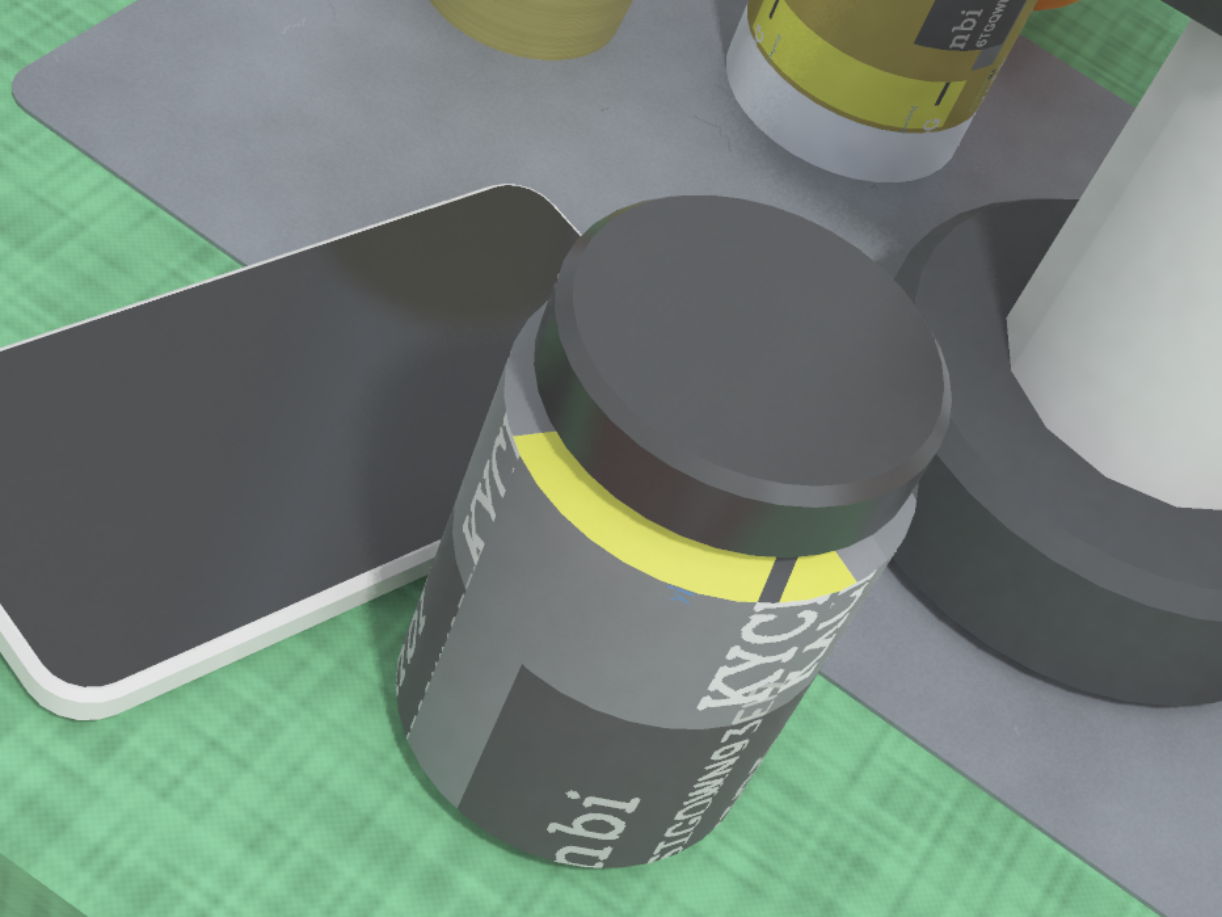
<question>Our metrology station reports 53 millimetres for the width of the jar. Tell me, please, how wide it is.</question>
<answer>53 millimetres</answer>
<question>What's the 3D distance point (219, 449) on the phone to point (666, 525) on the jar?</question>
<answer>103 millimetres</answer>
